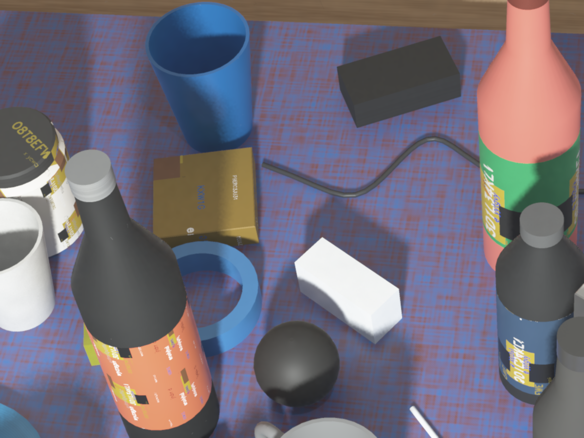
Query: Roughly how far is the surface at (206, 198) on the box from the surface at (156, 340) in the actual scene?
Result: Roughly 10.4 inches.
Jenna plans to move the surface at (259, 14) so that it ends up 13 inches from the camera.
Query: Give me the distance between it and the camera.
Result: The surface at (259, 14) sits about 63.3 inches away.
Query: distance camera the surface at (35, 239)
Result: I'd estimate 51 inches.
